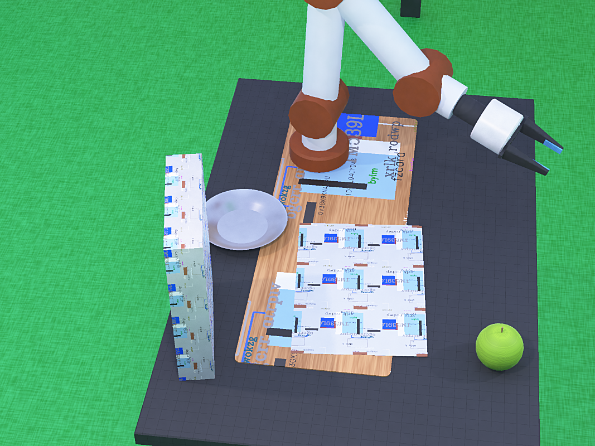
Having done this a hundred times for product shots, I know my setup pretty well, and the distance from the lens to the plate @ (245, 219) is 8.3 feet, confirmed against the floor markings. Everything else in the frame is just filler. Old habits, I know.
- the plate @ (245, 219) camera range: 8.3 feet
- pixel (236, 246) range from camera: 8.1 feet
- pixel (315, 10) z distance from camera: 7.9 feet
